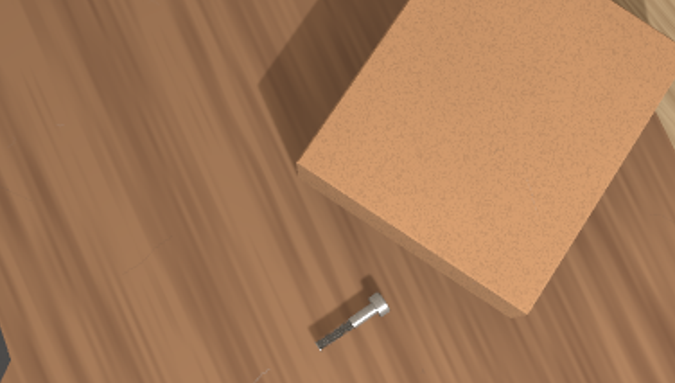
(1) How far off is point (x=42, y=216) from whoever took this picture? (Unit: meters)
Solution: 0.358 m
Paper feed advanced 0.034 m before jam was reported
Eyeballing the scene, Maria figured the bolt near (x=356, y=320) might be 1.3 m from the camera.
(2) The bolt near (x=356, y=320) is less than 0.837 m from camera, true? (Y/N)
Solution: Y
